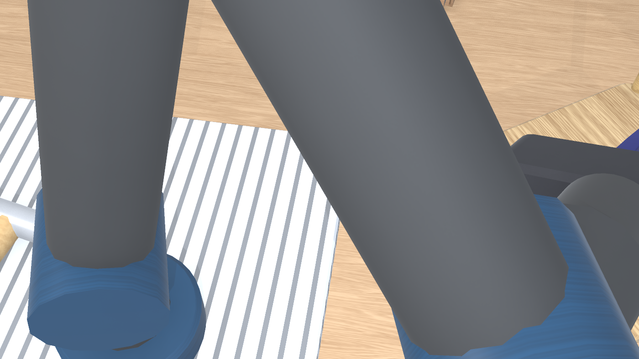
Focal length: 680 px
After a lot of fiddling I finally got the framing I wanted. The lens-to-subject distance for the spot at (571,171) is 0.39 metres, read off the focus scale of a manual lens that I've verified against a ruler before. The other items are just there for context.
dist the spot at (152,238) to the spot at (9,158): 0.322 metres
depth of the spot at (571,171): 0.39 metres
